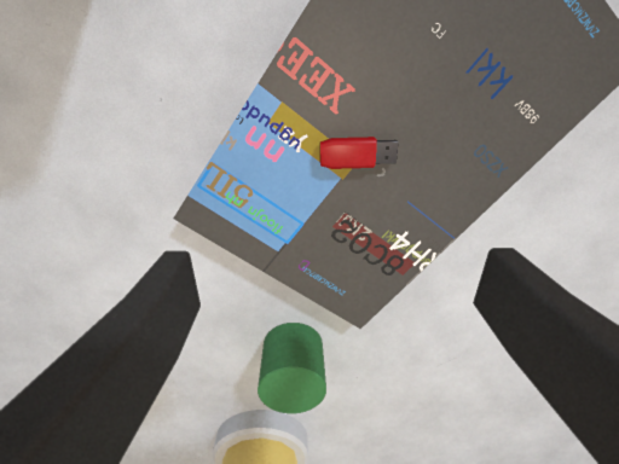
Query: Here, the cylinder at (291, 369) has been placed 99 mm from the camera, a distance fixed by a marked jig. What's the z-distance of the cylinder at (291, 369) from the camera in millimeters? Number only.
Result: 99
